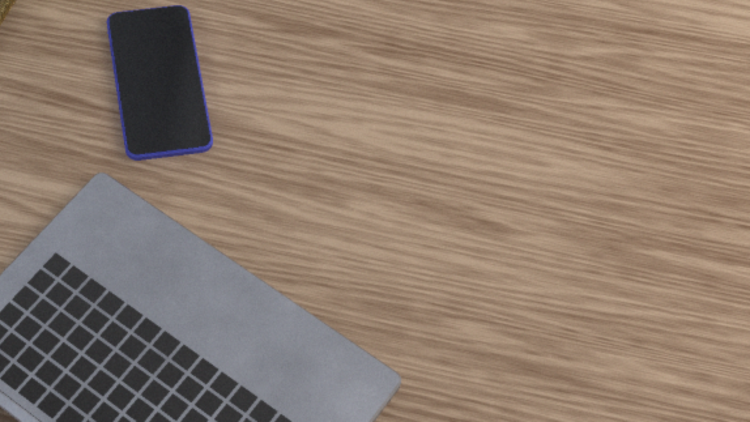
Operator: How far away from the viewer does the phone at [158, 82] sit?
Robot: 1.37 metres or so.
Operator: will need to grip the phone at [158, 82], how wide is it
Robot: Probably around 0.07 metres.
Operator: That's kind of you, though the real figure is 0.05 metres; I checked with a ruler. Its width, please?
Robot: You said it's 0.05 metres.
